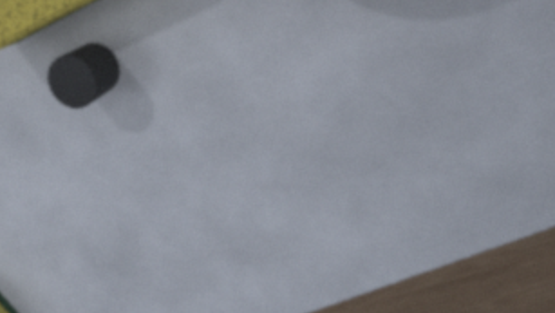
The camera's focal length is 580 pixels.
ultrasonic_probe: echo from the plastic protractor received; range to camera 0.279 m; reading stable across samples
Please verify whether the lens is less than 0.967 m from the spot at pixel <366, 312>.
no
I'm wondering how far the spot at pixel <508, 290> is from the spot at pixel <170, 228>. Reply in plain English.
About 0.919 m apart.
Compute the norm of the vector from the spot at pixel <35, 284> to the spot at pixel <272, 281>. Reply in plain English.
Roughly 0.165 m in a straight line.
